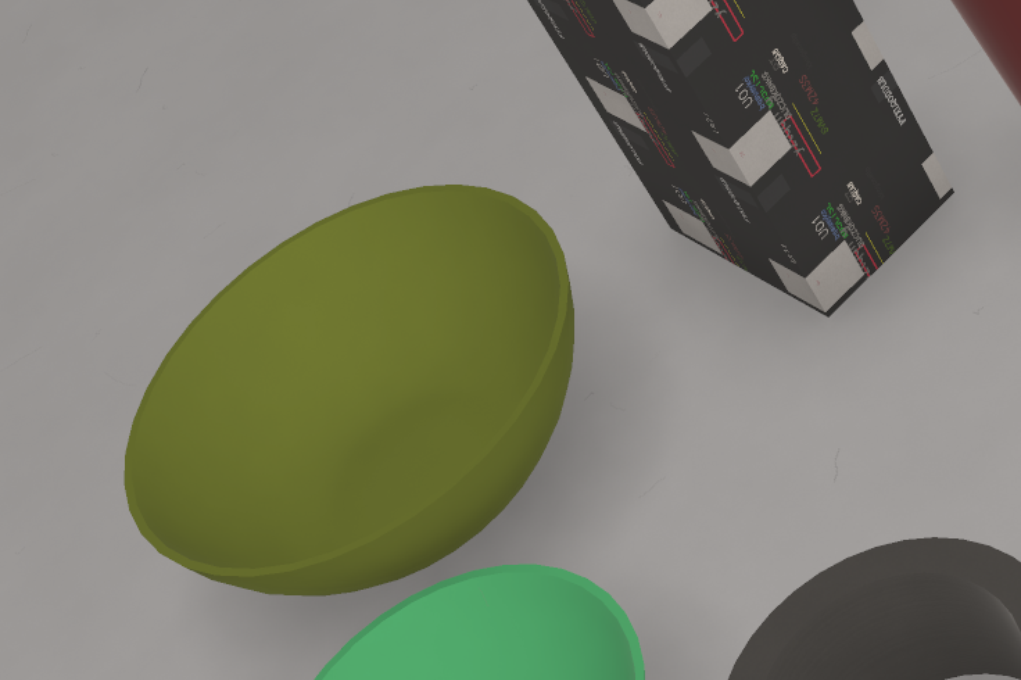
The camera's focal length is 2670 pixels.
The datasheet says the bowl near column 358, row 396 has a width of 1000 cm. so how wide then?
About 16 cm, going by the photo. Is 1000 cm a typo?
